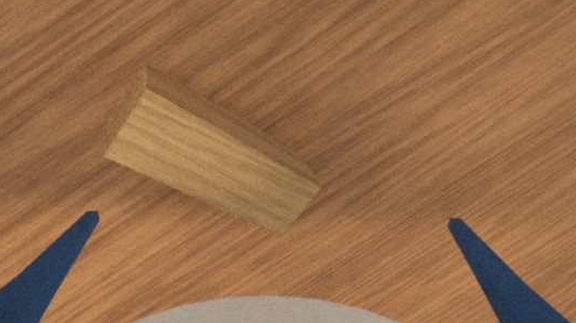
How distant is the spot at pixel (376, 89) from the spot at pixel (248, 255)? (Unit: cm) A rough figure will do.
13 centimetres
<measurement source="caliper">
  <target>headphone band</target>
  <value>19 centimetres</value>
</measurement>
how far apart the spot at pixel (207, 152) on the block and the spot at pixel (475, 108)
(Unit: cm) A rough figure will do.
18 centimetres
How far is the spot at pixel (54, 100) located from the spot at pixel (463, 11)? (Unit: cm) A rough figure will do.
21 centimetres
